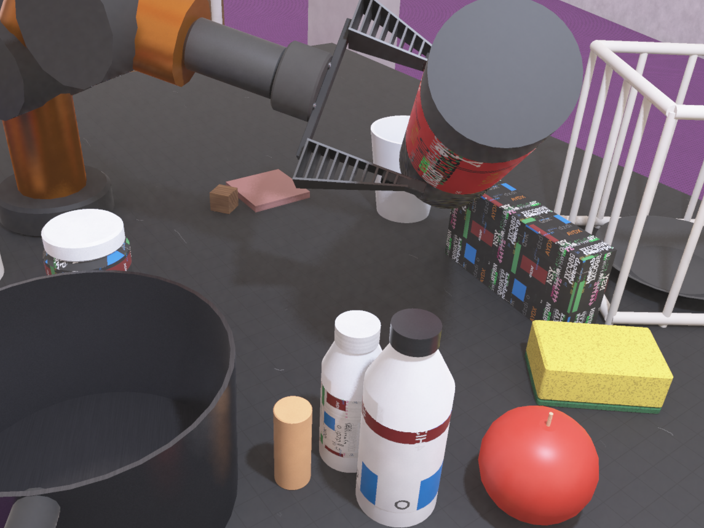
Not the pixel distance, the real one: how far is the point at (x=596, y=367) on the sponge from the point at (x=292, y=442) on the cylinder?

25.1 cm

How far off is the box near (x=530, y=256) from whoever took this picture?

64.7 cm

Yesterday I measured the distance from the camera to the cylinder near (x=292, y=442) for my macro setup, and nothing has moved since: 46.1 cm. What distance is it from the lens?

46.1 cm

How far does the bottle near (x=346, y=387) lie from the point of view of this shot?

46 cm

